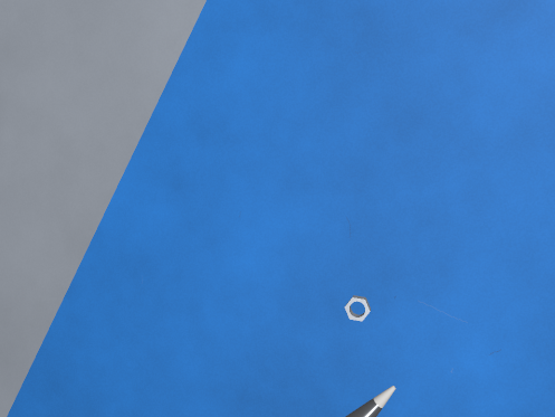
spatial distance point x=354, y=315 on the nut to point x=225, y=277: 6.3 centimeters
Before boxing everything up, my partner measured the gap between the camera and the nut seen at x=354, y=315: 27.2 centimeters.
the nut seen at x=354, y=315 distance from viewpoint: 27.2 centimeters
